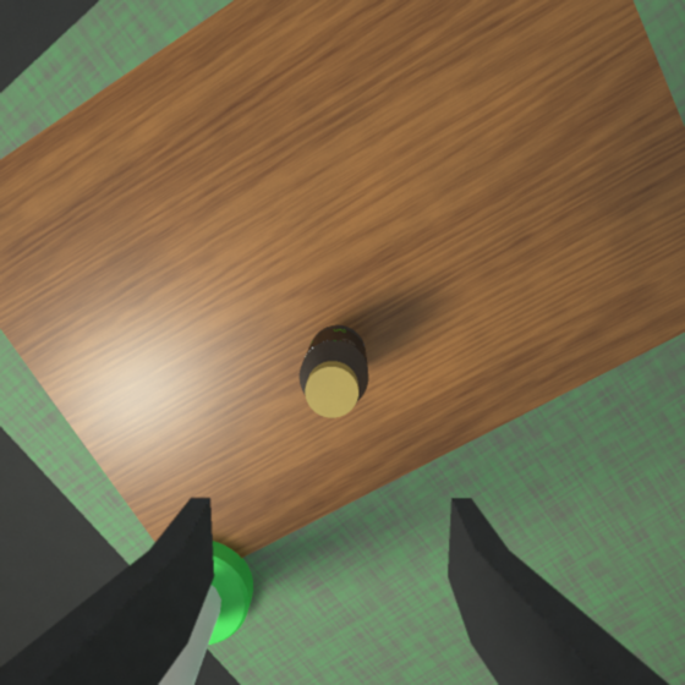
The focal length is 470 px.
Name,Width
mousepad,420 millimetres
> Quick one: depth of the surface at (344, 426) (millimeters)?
373 millimetres
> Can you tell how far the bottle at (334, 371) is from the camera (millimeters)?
261 millimetres
